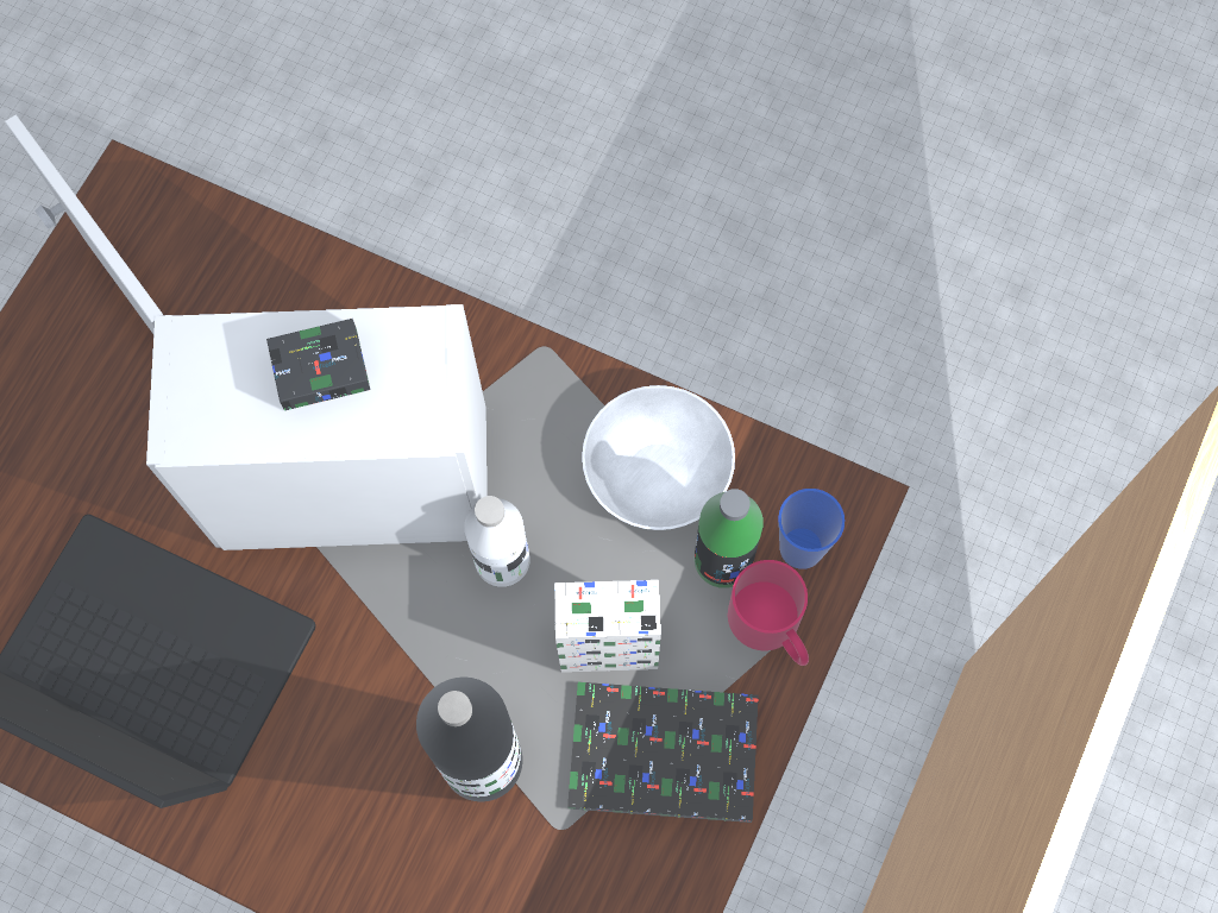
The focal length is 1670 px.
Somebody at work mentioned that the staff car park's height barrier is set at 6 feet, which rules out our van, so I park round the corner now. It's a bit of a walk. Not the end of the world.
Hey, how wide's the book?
0.4 feet
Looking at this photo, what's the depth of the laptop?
6 feet
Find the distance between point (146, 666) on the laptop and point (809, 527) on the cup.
2.5 feet
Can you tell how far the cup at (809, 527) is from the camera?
6.2 feet
